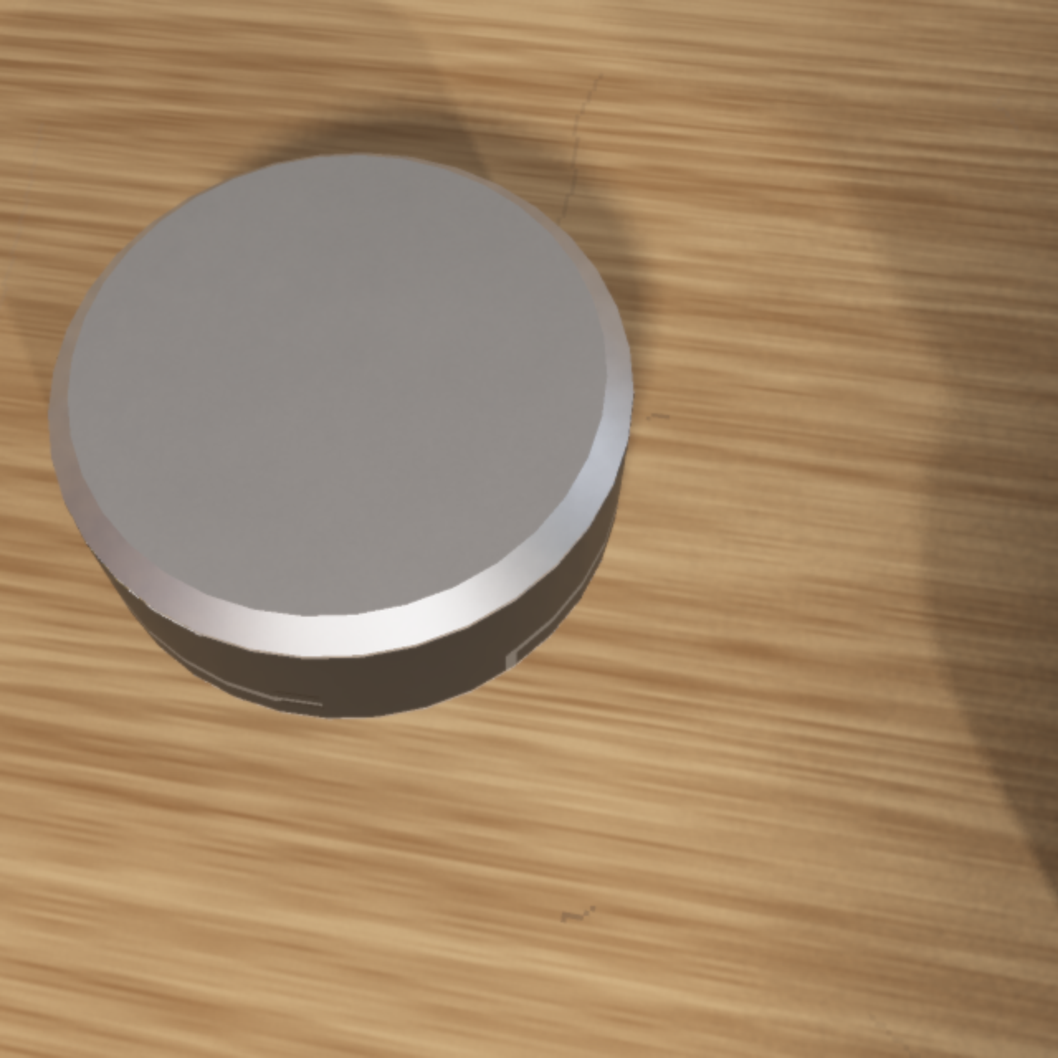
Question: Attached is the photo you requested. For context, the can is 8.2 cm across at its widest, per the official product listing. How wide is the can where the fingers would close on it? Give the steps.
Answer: Real size ≈ 8.2 cm (your figure)
So the width is 8.2 cm.
